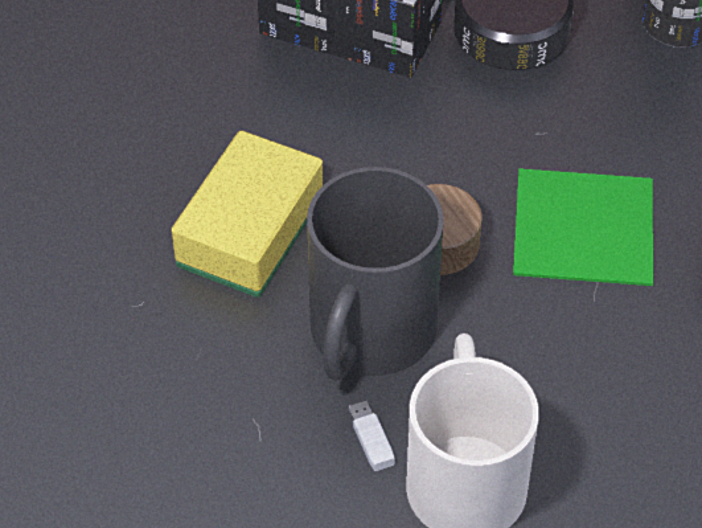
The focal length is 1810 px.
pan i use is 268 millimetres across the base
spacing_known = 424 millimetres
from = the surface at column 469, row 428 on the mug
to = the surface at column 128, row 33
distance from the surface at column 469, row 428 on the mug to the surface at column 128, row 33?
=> 424 millimetres.
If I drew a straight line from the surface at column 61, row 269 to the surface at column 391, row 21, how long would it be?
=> About 288 millimetres.
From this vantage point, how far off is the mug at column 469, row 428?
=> About 1096 millimetres.
